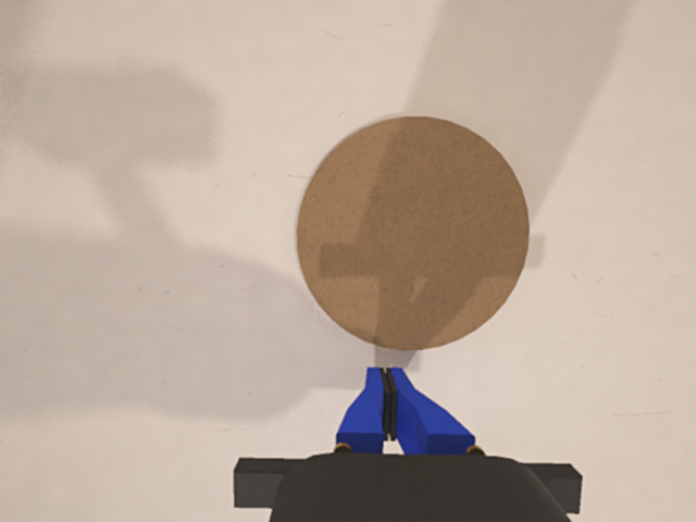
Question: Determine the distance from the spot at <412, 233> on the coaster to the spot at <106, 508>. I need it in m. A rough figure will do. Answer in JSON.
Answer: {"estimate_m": 0.2}

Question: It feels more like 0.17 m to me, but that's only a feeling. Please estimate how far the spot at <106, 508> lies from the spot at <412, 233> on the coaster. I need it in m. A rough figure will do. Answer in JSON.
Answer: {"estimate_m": 0.2}

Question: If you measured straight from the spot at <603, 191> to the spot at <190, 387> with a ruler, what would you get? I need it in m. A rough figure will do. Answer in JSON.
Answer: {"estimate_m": 0.21}

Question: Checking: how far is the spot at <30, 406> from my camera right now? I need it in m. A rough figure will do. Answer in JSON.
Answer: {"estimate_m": 0.16}

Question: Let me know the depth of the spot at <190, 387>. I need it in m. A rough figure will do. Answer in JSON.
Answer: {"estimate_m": 0.16}

